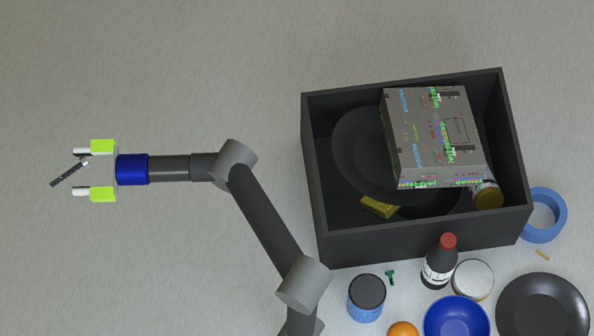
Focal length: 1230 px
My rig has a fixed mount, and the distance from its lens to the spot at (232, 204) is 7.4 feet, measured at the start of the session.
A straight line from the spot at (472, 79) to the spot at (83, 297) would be 2.6 feet long.
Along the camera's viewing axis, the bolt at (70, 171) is 6.3 feet out.
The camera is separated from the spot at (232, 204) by 7.4 feet.
